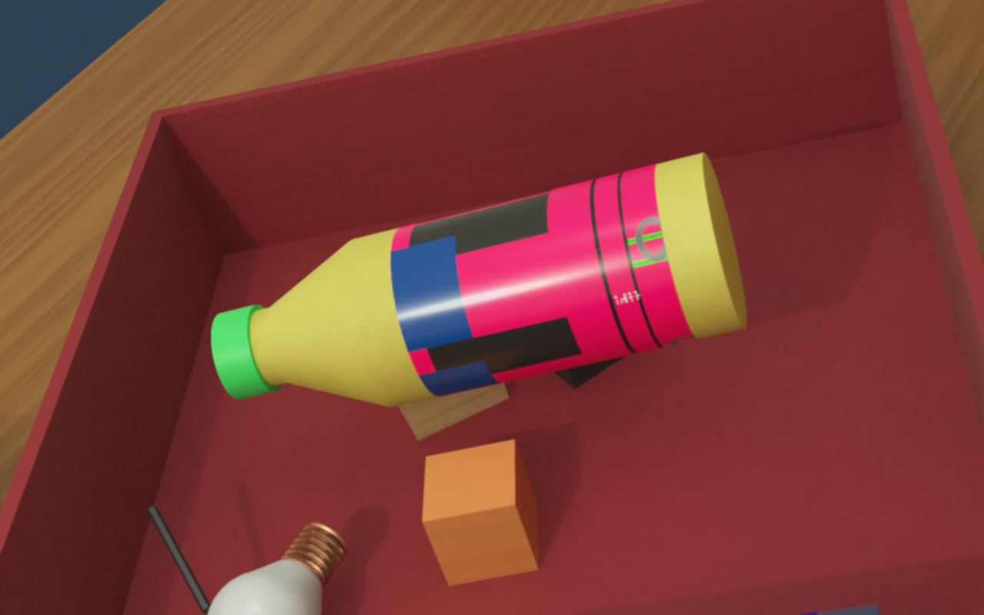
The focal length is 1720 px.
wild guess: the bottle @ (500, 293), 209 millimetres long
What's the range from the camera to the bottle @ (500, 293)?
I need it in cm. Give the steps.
Physical size ≈ 17.3 cm
Opposite edges: (214, 357), (732, 238)
Size in pixels = √((732 - 214)² + (357 - 238)²) = 531 px
Depth = focal length × physical size / size in pixels = 1720 × 17.3 / 531 = 56.0 cm
